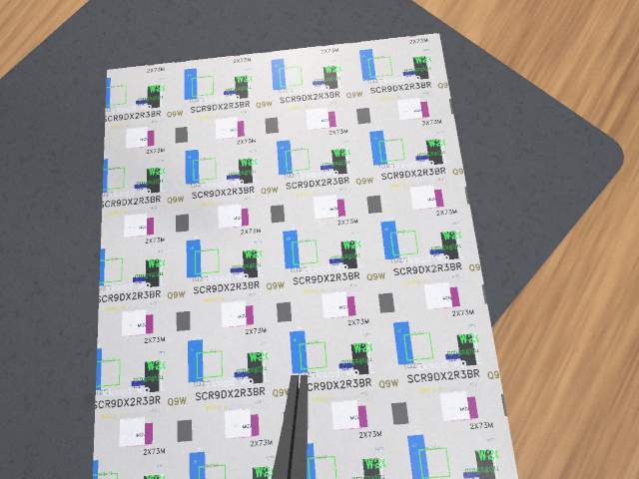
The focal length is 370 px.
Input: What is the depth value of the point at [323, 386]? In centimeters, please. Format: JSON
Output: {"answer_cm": 19}
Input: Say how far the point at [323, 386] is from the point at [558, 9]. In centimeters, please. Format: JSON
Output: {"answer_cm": 26.5}
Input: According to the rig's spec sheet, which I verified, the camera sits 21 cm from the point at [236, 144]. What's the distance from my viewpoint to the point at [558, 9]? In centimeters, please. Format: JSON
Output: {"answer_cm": 21.9}
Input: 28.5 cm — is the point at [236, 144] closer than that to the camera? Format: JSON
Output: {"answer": true}
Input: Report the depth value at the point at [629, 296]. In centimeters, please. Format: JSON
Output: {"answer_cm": 18.4}
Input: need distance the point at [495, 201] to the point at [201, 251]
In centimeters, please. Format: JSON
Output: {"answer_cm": 16}
